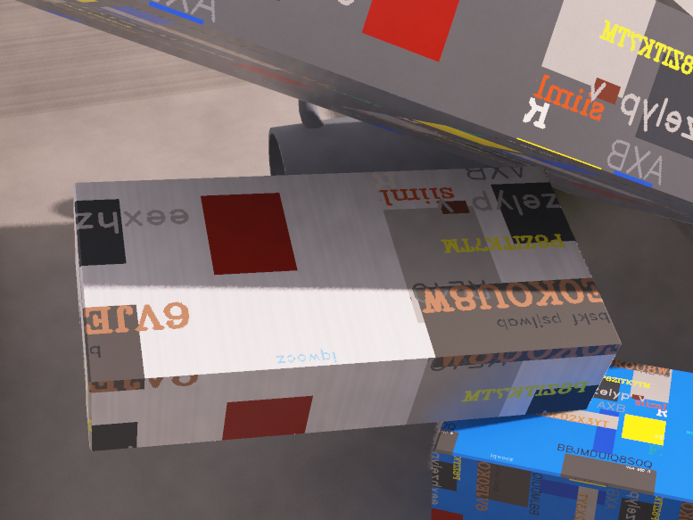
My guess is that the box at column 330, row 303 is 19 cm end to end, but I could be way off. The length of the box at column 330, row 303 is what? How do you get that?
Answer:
Distance ≈ 40.2 cm
Edge pixels: (79, 317), (592, 278)
Size in the image = √((592 − 79)² + (317 − 278)²) = 514 px
Focal length ≈ 1180 px
Real size = distance × size in the image ÷ focal length = 40.2 × 514 ÷ 1180 = 17.5 cm
